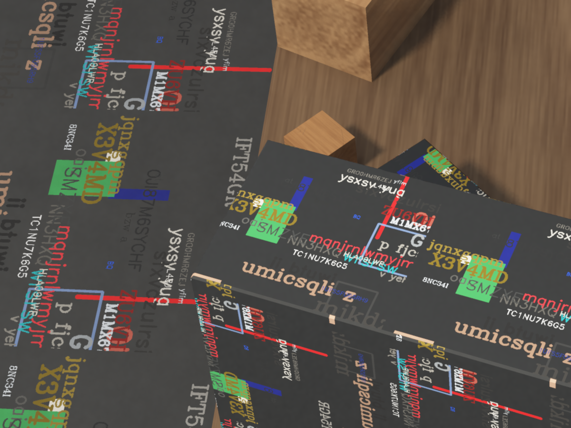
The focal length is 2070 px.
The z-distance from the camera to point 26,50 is 224 cm.
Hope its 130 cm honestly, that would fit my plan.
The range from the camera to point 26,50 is 224 cm.
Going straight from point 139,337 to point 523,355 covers 135 cm.
